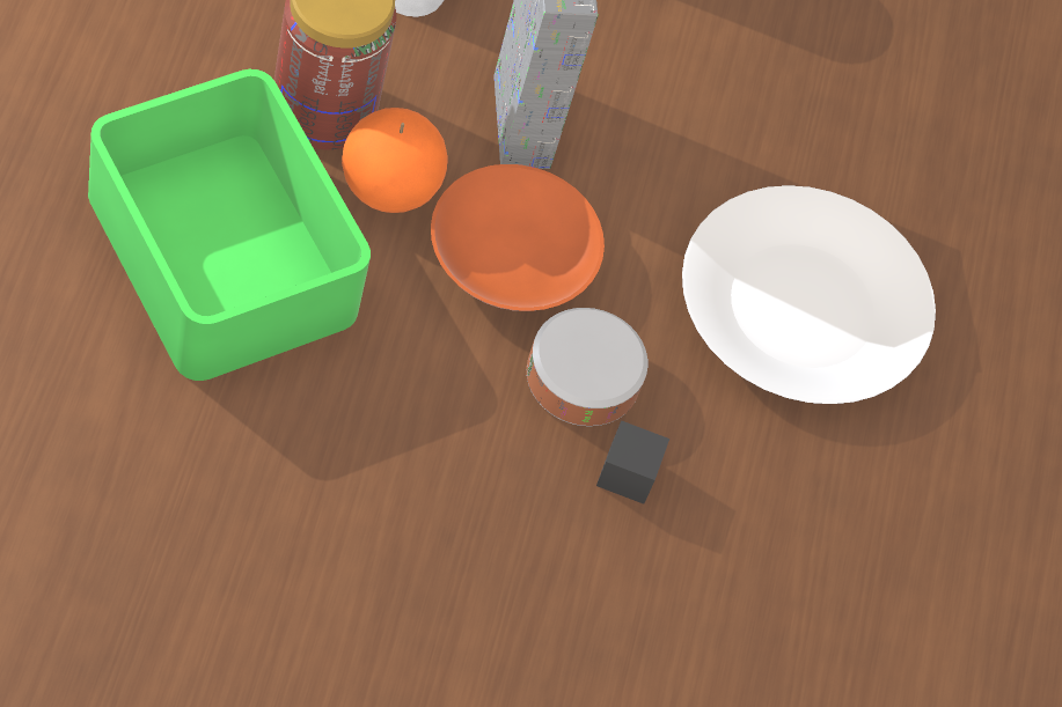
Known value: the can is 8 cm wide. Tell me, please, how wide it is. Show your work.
Real size = 8.0 cm (given)
No estimate is needed, so the answer is 8.0 cm.
